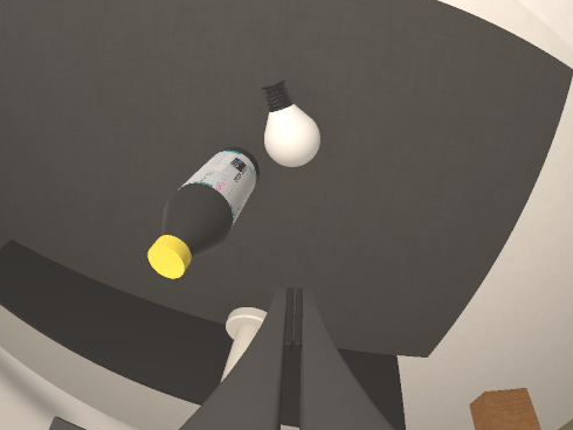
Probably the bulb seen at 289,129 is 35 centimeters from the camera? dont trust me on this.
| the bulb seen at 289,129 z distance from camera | 27.1 centimeters |
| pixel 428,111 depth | 28.9 centimeters |
